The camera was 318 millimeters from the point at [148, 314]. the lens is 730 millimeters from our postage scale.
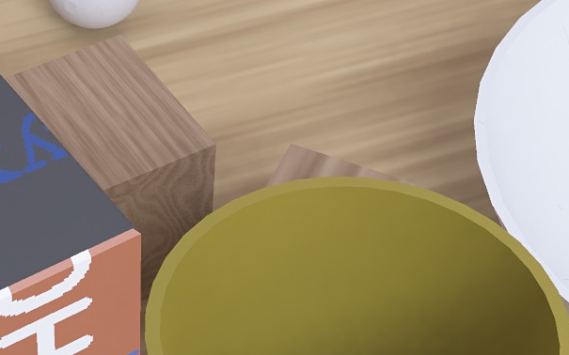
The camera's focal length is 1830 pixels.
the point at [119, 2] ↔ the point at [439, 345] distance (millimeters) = 160
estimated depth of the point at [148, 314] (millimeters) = 318
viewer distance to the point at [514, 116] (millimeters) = 433
